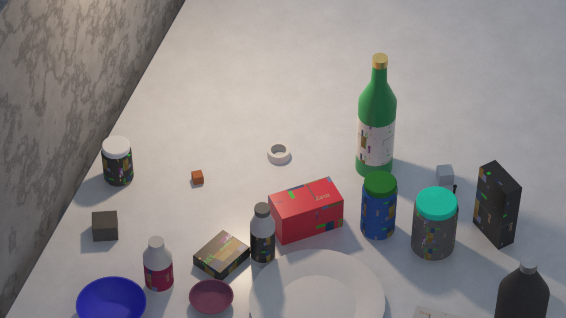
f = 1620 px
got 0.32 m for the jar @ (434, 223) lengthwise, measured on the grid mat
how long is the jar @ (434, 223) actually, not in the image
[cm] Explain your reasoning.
Actual span ≈ 32.0 cm (given)
No estimate is needed, so the answer is 32.0 cm.
